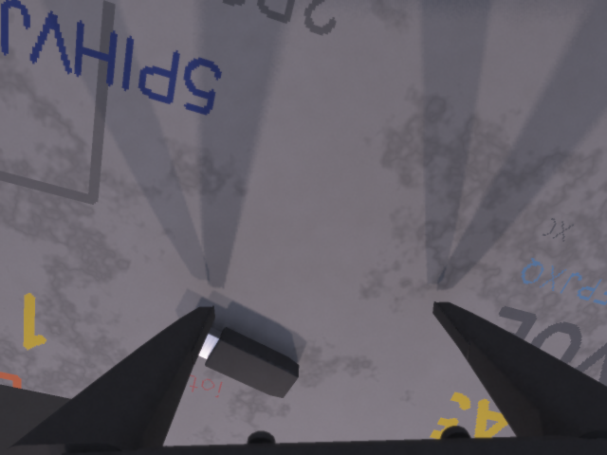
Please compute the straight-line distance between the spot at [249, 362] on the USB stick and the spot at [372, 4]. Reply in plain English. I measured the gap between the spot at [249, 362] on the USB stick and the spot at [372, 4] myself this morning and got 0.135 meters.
It comes to 0.135 meters.
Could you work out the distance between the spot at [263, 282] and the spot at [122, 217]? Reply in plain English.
0.058 meters
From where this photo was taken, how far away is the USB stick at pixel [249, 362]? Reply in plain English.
0.131 meters from the camera.
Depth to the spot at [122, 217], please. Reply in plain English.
It's 0.12 meters away.
